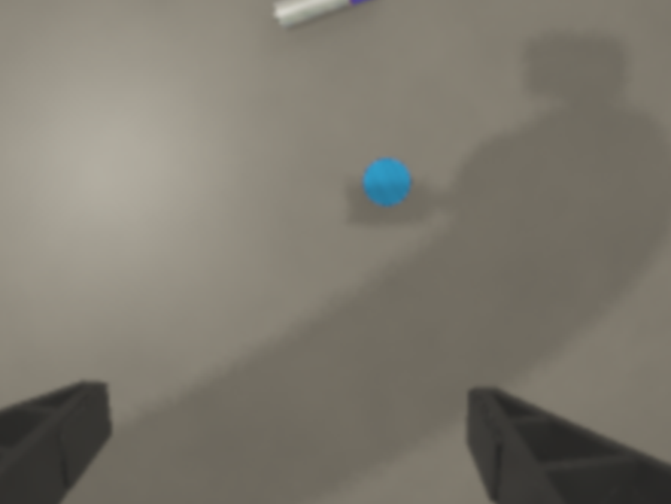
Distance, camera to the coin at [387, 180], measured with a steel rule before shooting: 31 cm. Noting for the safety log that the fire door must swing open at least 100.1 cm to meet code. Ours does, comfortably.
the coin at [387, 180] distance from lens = 31 cm.
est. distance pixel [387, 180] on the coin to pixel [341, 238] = 3.5 cm.
